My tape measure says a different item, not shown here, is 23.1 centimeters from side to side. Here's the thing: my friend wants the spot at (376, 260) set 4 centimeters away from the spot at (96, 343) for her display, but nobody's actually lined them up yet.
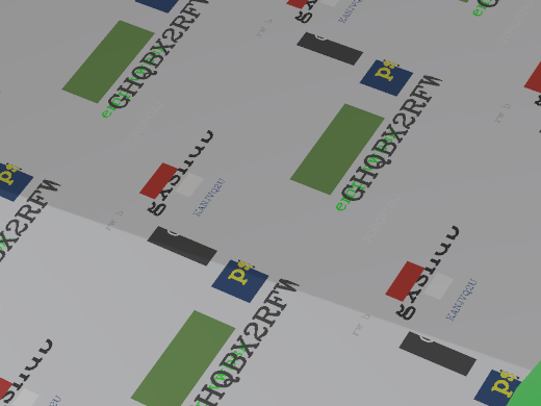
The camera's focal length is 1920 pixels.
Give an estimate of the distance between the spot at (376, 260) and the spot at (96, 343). Looks like 5.3 centimeters.
